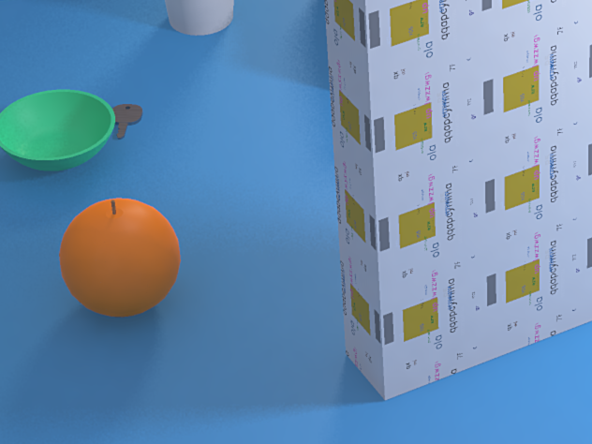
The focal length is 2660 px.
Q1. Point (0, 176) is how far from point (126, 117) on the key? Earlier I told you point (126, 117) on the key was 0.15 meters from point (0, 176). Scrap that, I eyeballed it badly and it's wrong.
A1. 0.11 meters

